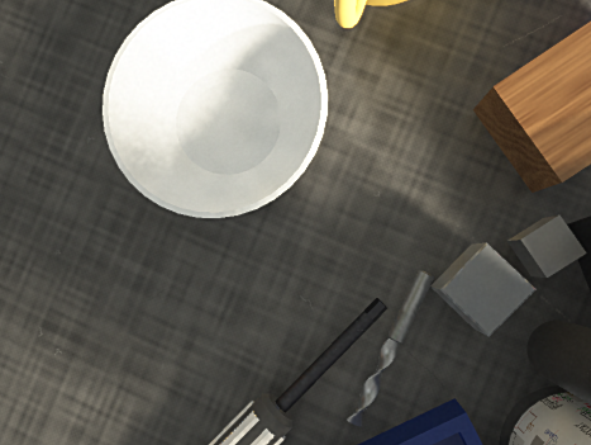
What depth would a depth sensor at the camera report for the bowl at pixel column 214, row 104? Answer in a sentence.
The camera is separated from the bowl at pixel column 214, row 104 by 311 millimeters.

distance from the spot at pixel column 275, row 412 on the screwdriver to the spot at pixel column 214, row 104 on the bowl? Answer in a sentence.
Between the spot at pixel column 275, row 412 on the screwdriver and the spot at pixel column 214, row 104 on the bowl, the distance is 174 millimeters.

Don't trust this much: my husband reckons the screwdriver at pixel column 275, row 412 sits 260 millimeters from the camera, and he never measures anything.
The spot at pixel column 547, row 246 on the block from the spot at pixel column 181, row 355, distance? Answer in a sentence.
Measured point to point, the spot at pixel column 547, row 246 on the block and the spot at pixel column 181, row 355 are 206 millimeters apart.

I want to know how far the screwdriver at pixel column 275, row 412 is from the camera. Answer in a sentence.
Relative to the camera, the screwdriver at pixel column 275, row 412 sits at a depth of 277 millimeters.

